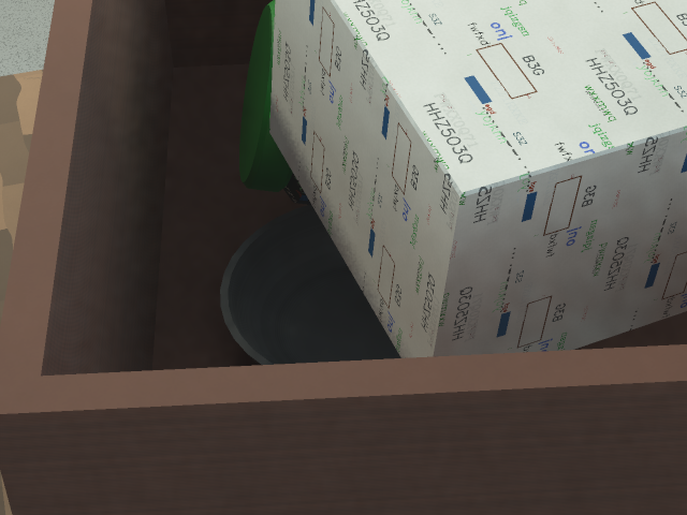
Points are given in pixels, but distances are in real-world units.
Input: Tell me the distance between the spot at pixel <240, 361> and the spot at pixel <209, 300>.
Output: 1.4 in.
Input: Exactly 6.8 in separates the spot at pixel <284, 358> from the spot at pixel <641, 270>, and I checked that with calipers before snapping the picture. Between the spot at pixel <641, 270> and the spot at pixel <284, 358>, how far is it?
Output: 6.8 in.
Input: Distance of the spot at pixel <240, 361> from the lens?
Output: 25 in.
